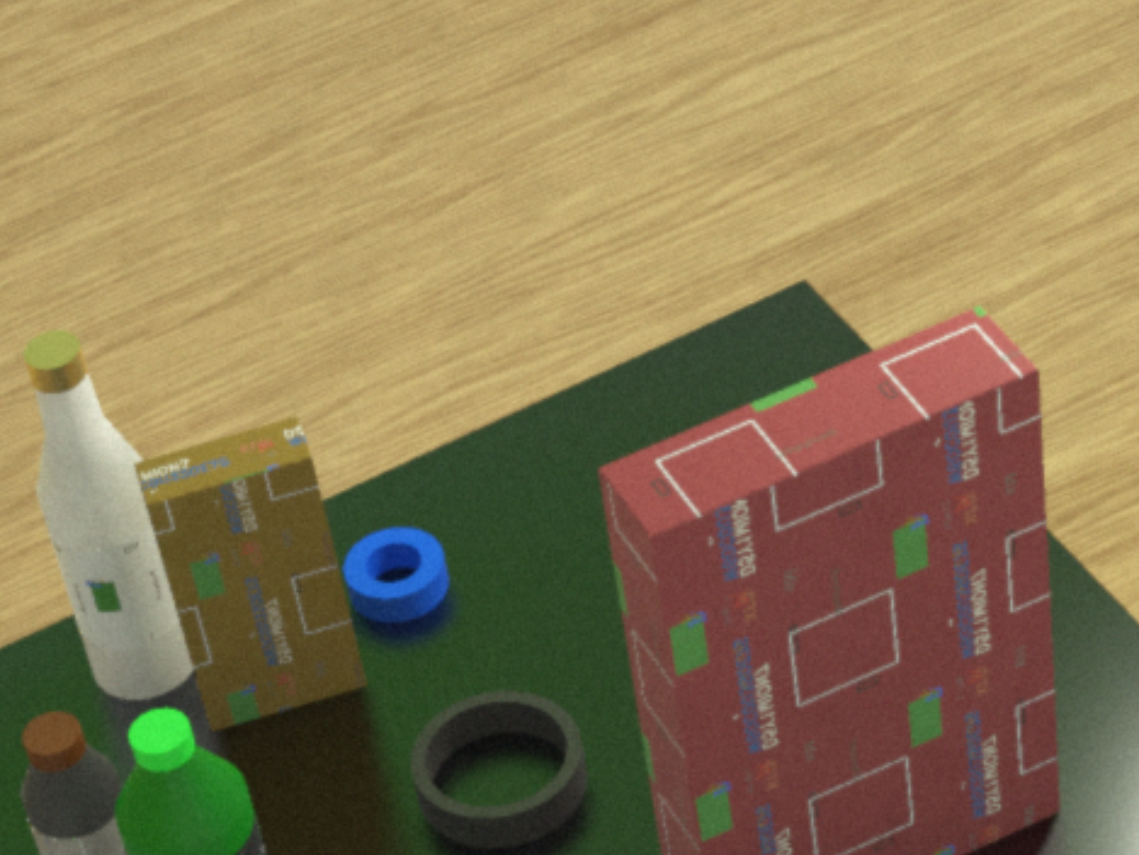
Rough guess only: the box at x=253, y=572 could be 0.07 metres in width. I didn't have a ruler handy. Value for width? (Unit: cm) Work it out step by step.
Distance ≈ 199.6 cm
Endpoints: (174, 596), (333, 550)
Span in pixels = √((333 − 174)² + (596 − 550)²) = 166 px
Focal length ≈ 3770 px
True span = distance × span in pixels / focal length = 199.6 × 166 / 3770 = 8.8 cm
